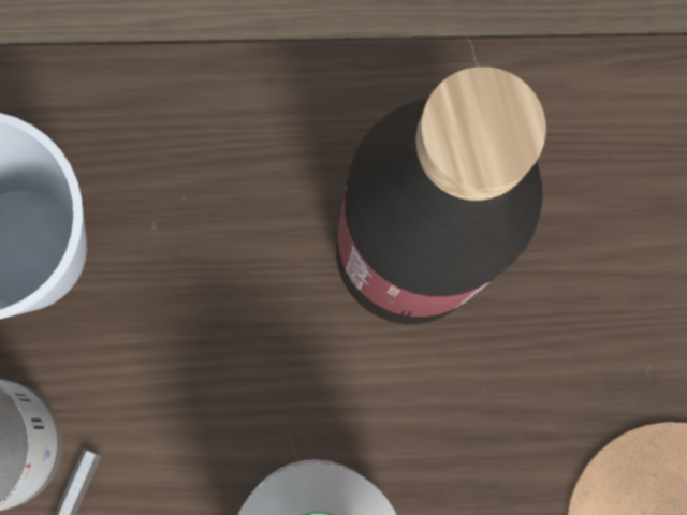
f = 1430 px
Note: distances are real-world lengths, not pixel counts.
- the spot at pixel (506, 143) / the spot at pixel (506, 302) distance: 234 mm
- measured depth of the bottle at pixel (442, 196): 369 mm
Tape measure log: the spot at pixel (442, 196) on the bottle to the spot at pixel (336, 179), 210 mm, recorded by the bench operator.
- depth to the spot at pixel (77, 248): 493 mm
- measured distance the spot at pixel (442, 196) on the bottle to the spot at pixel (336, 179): 210 mm
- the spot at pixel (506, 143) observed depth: 344 mm
